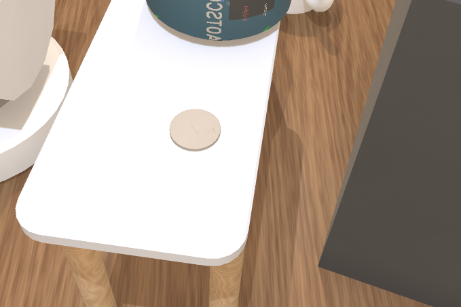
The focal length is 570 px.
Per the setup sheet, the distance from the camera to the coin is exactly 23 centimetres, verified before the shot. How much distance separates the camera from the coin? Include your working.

Depth: about 23.0 cm, as given
There's nothing to calculate: the depth is 23.0 cm.
